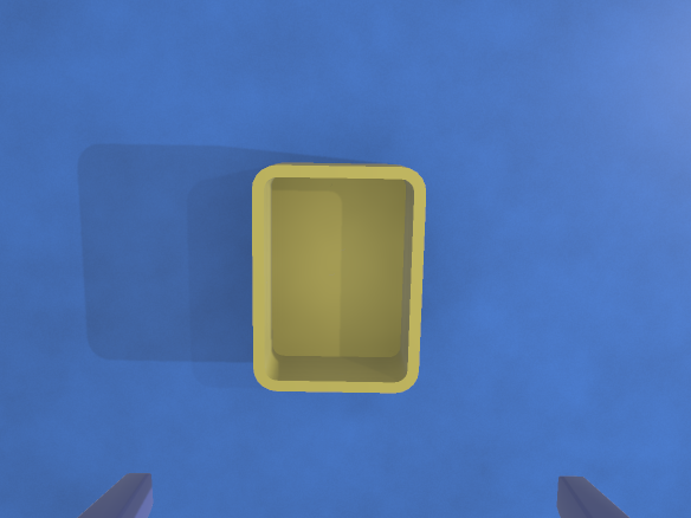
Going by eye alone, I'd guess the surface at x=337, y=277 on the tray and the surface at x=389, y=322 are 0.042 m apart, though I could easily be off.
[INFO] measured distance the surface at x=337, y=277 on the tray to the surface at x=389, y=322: 0.034 m
